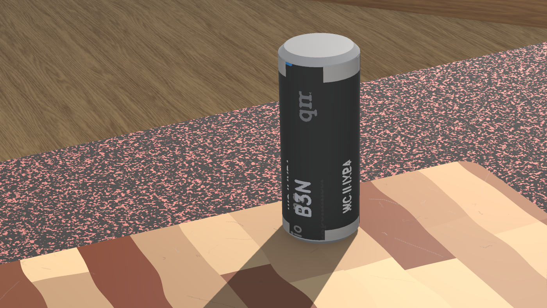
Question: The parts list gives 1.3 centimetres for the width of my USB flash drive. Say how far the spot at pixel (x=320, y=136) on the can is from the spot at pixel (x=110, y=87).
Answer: 285.1 centimetres

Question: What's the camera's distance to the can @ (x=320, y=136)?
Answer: 80.3 centimetres

